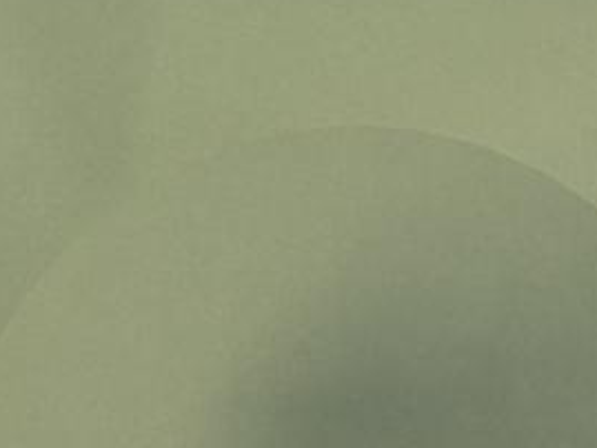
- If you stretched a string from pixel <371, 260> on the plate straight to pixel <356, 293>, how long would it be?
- About 5 millimeters.
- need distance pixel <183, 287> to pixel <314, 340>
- About 19 millimeters.
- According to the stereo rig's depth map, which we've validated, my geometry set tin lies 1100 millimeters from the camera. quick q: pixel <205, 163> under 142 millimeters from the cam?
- No.
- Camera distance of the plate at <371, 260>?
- About 170 millimeters.
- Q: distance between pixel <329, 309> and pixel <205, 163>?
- About 27 millimeters.
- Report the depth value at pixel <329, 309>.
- About 168 millimeters.
